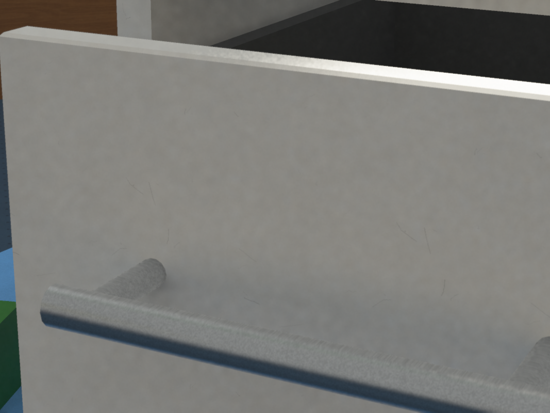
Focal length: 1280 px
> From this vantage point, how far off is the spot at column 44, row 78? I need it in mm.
336mm
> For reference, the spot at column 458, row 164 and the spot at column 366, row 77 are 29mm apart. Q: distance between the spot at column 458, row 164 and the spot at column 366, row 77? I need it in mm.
29mm
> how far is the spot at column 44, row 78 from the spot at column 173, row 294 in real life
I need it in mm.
65mm
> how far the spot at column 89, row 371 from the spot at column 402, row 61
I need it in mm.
258mm
